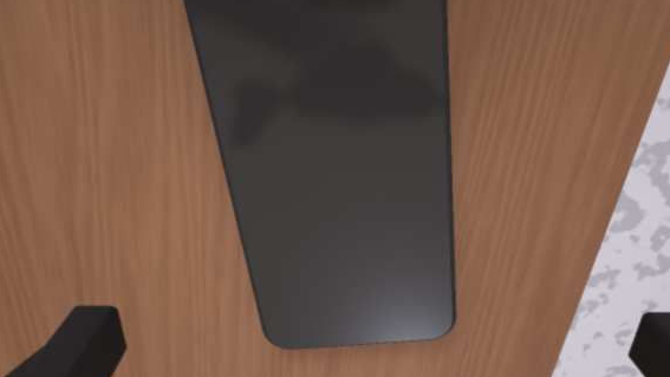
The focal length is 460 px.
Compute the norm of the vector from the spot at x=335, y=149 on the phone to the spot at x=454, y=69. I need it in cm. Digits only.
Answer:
5
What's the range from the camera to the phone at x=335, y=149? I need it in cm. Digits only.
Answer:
15
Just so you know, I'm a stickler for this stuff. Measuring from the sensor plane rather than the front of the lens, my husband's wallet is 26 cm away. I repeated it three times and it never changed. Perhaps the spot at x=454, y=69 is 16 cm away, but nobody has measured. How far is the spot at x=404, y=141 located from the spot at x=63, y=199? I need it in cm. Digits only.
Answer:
13
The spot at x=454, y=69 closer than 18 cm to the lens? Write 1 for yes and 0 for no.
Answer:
1
